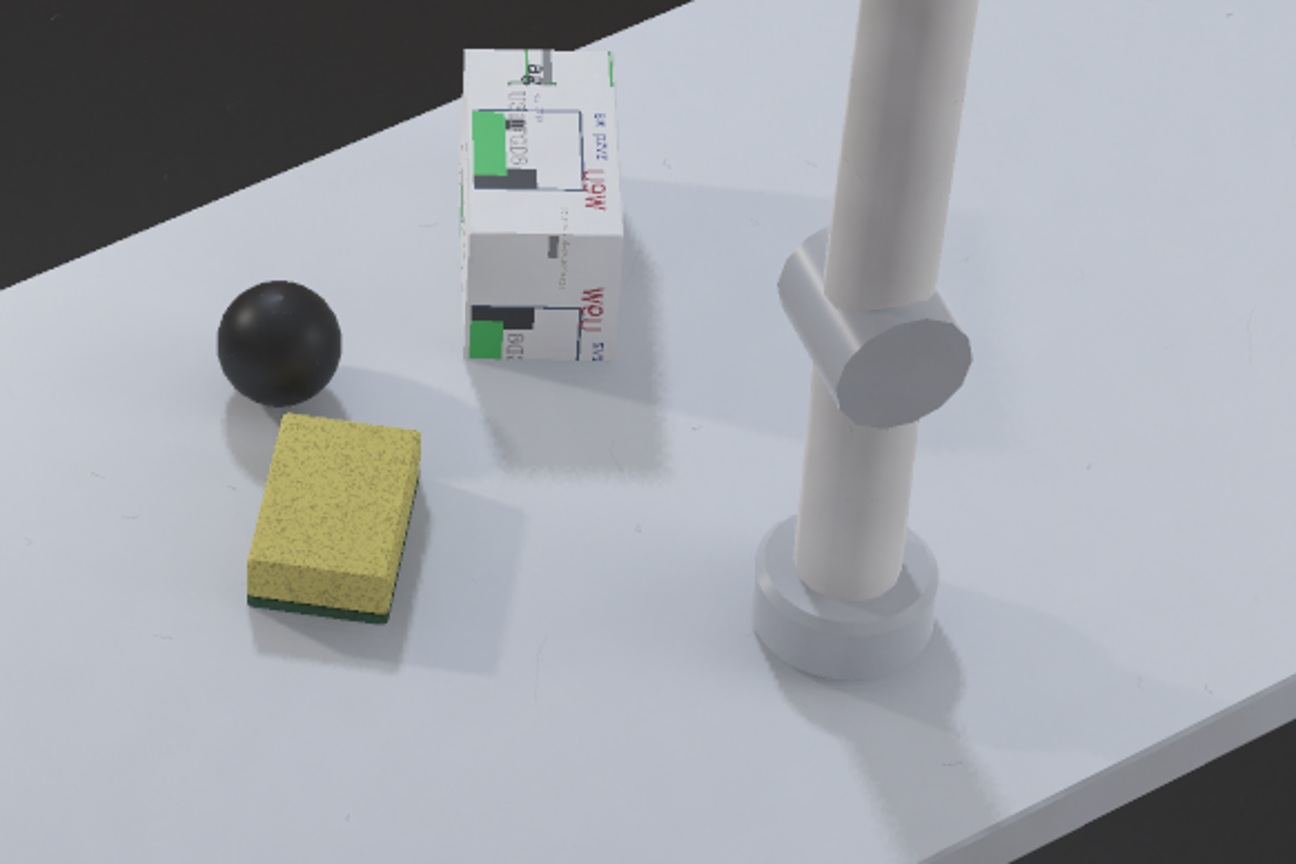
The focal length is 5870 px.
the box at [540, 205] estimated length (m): 0.15
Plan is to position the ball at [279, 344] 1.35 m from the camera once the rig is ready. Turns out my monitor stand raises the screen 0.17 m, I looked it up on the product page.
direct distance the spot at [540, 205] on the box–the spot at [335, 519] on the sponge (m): 0.18
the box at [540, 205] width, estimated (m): 0.07
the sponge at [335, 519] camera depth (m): 2.56
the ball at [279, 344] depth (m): 2.62
